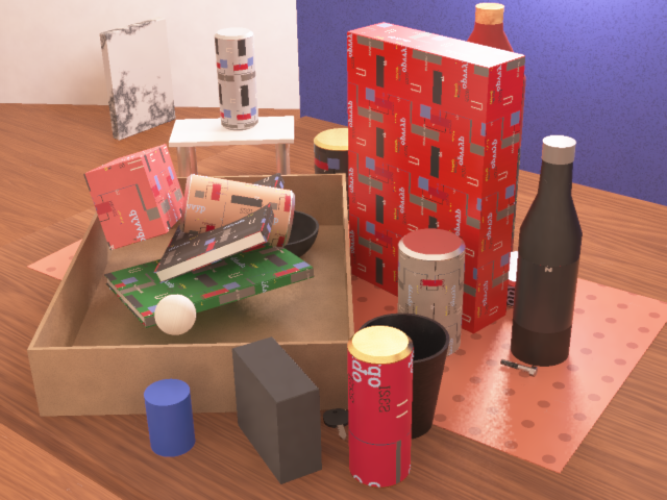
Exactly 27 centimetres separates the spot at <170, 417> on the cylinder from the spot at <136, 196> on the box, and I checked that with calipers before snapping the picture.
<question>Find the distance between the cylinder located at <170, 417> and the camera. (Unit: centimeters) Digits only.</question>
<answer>83.2</answer>
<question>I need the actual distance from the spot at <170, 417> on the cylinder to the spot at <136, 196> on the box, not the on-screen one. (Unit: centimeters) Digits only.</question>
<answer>27</answer>
